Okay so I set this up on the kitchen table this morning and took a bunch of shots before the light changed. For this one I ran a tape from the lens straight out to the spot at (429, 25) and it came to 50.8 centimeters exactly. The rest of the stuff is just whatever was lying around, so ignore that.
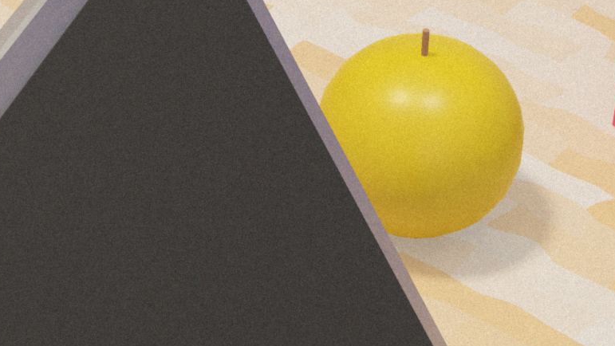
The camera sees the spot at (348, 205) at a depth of 33 centimeters.
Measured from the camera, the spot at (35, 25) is 24.4 centimeters away.
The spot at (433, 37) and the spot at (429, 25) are 10.4 centimeters apart.
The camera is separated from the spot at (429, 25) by 50.8 centimeters.
